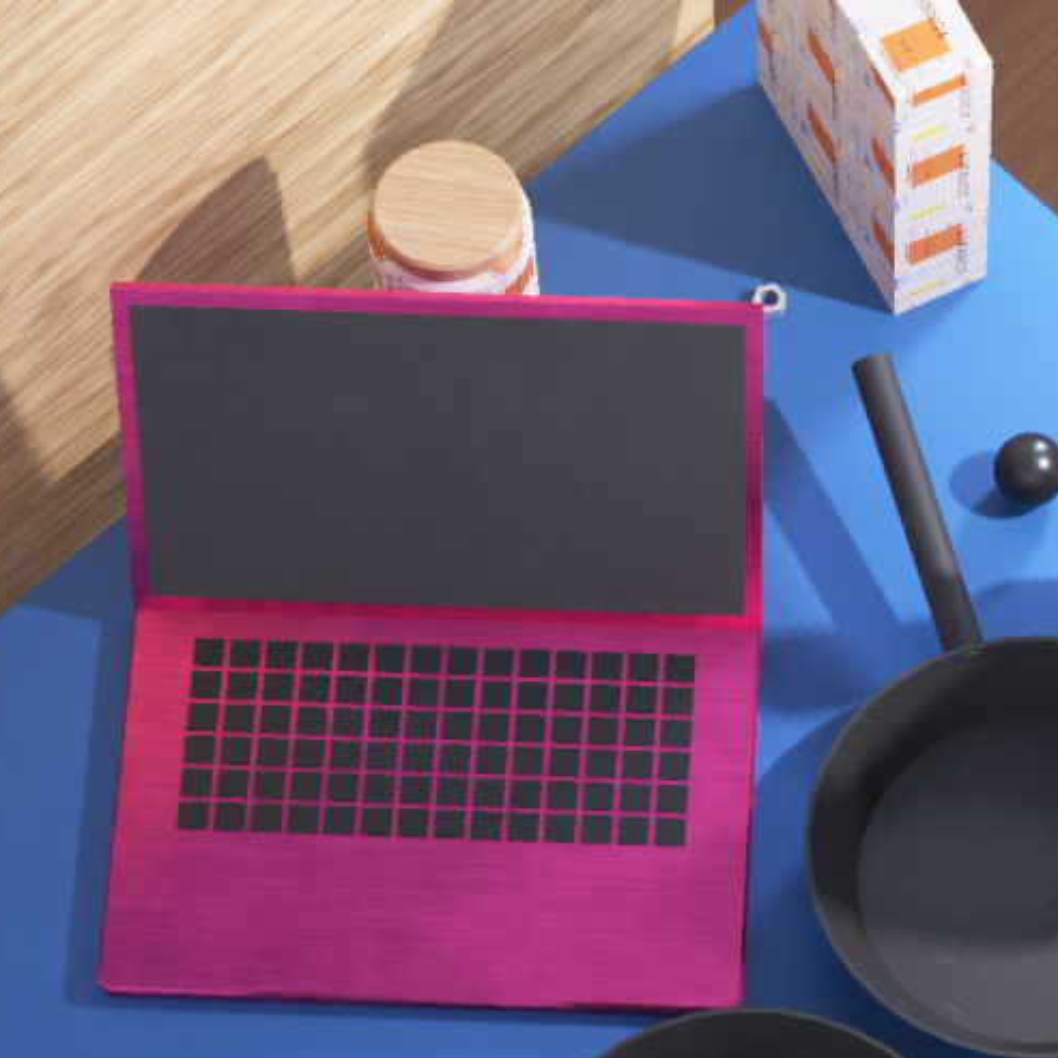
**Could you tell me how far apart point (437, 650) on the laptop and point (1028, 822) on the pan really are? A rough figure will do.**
Roughly 1 foot in a straight line.

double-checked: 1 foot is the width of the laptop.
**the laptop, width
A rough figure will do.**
1 foot

